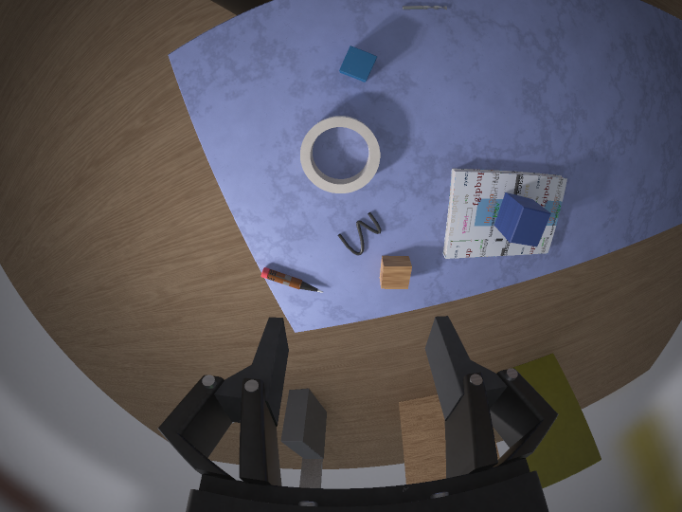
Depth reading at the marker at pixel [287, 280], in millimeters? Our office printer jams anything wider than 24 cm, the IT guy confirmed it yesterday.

459

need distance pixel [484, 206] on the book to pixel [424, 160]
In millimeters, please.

113

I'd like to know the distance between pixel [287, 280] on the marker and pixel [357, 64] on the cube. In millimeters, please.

338

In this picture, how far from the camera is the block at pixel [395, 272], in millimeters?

427

